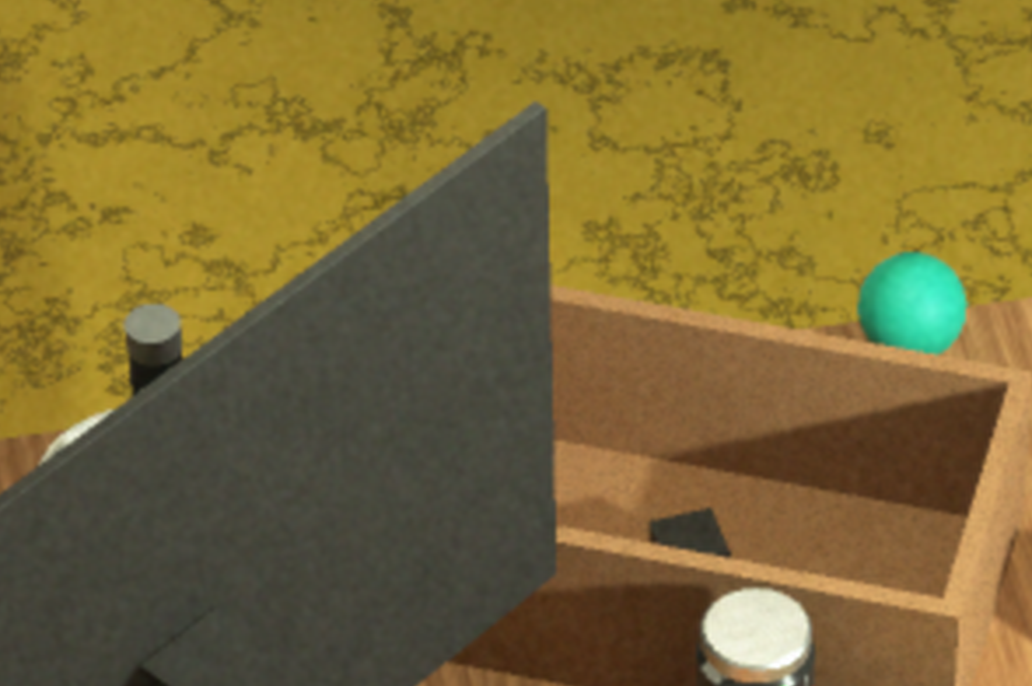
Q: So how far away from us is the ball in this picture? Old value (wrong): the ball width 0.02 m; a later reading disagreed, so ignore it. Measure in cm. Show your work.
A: Real span ~ 6.4 cm
Opposite edges: (858, 302), (963, 302)
Span in pixels = 963 - 858 = 105 px
Focal length ~ 5260 px
Depth = focal length * real span / span in pixels = 5260 * 6.4 / 105 = 320.6 cm
